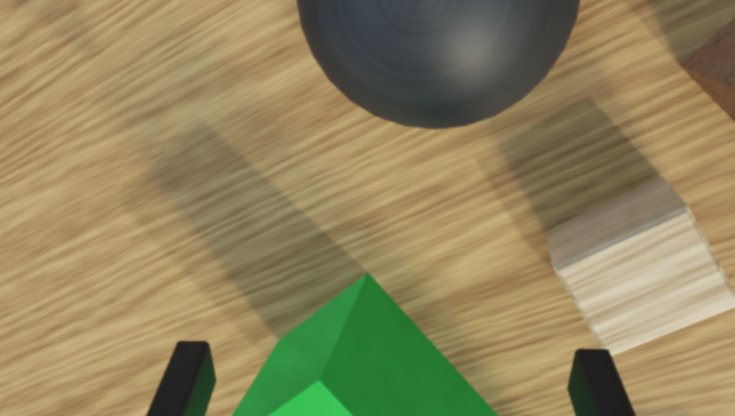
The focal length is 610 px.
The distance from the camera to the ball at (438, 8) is 12.1 cm.
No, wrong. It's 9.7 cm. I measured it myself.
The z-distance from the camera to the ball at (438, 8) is 9.7 cm.
